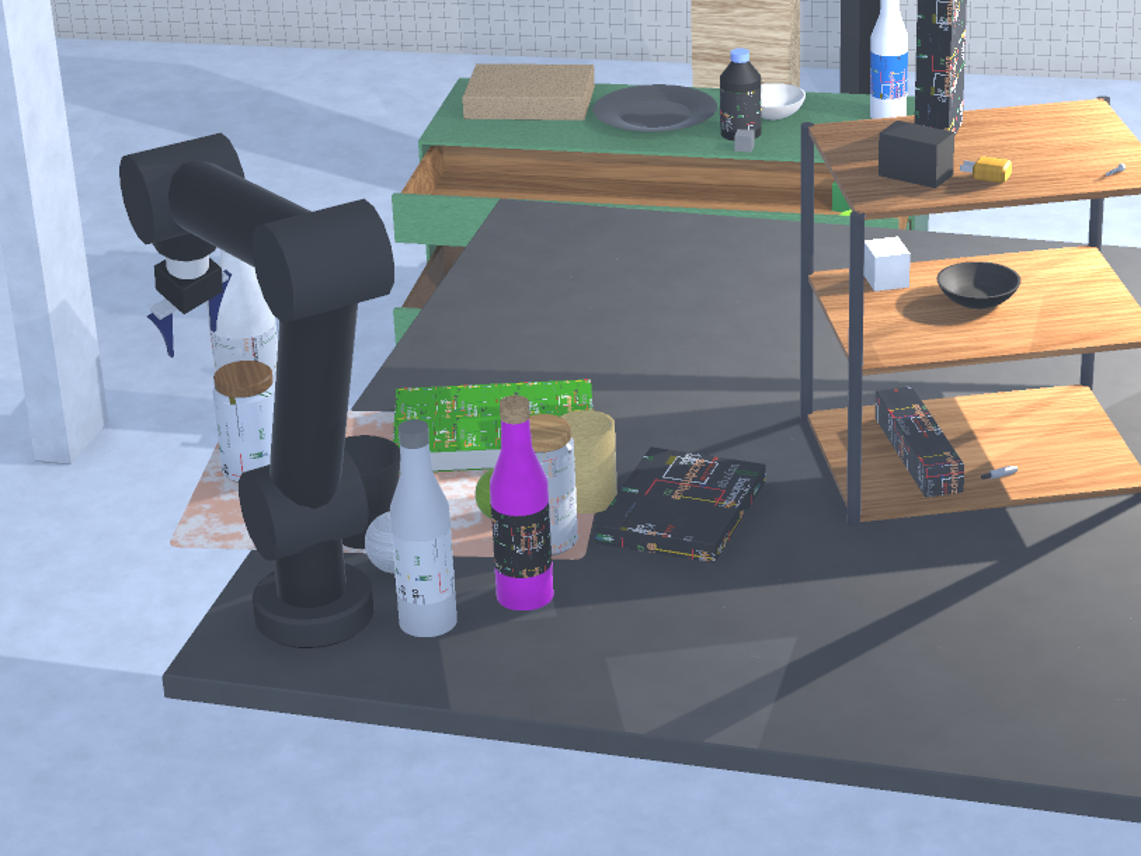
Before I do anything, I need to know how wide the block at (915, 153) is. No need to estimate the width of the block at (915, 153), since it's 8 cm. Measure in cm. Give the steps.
True span: about 8.0 cm (from the question)
There's nothing to calculate: the width is 8.0 cm.
